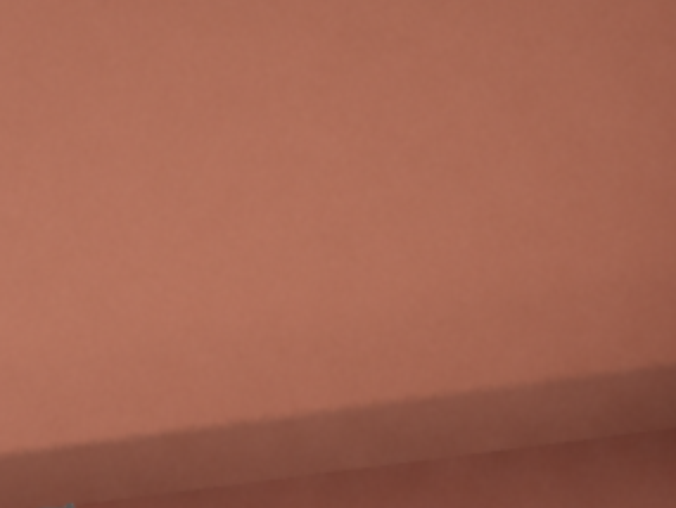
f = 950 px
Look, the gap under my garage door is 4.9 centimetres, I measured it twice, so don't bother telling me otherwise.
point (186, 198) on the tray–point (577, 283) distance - 10.2 centimetres
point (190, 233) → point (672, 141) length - 11.6 centimetres
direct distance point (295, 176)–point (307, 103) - 1.8 centimetres
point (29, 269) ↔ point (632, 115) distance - 15 centimetres
